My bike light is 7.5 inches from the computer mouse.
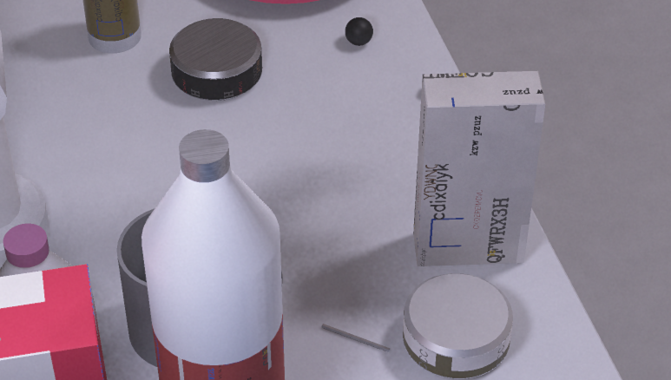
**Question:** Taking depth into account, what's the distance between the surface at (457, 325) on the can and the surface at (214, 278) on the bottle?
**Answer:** around 11.6 inches

